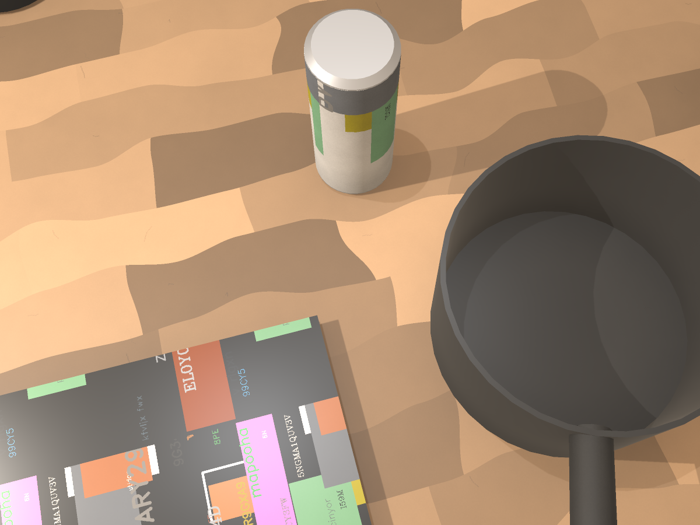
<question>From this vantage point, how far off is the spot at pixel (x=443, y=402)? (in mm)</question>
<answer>498 mm</answer>
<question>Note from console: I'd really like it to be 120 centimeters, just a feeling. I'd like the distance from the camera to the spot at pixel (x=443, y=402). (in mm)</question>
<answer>498 mm</answer>
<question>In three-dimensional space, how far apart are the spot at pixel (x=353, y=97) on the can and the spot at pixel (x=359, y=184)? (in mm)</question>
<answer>104 mm</answer>
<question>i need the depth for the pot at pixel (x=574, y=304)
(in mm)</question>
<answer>516 mm</answer>
